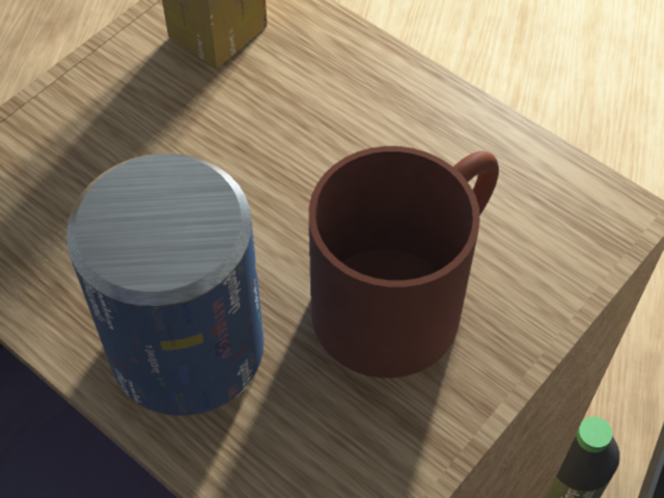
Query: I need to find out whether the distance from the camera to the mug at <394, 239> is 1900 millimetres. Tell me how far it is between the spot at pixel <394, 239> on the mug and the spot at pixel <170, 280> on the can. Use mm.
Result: Just about 158 mm.
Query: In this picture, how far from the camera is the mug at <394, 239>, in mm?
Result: I'd estimate 546 mm.
